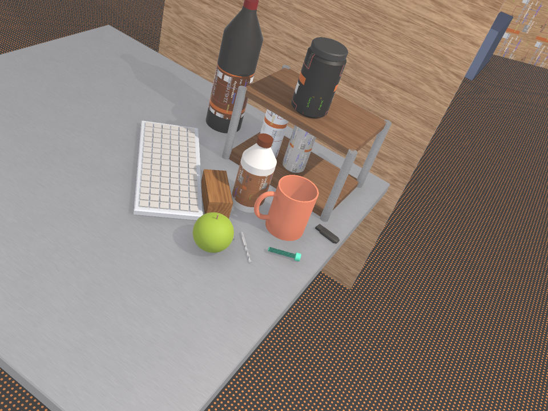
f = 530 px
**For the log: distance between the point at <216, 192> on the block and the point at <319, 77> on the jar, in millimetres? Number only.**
297

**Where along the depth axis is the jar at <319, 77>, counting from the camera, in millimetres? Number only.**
1016

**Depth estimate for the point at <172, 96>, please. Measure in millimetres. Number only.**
1346

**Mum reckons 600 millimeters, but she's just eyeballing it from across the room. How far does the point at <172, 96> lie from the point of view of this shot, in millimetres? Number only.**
1346

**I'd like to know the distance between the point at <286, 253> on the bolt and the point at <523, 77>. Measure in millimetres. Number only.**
3620

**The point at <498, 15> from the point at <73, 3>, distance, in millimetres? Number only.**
2791

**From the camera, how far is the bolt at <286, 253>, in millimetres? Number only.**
1015

